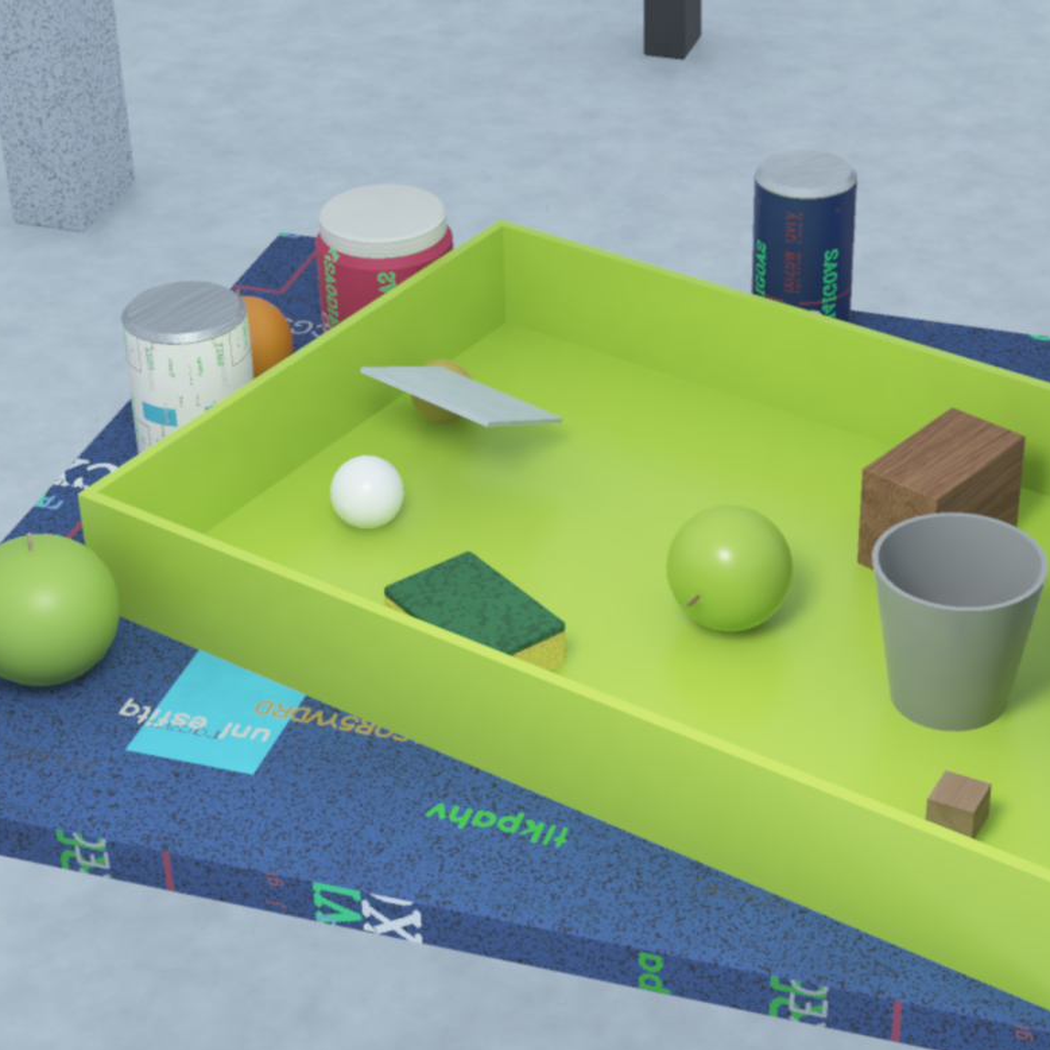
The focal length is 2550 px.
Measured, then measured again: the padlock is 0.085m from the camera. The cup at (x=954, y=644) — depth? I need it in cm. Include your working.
Physical size ≈ 7.8 cm
Endpoints: (882, 630), (1035, 611)
Size in pixels = √((1035 − 882)² + (630 − 611)²) = 154 px
Depth = focal length × physical size / size in pixels = 2550 × 7.8 / 154 = 129.2 cm
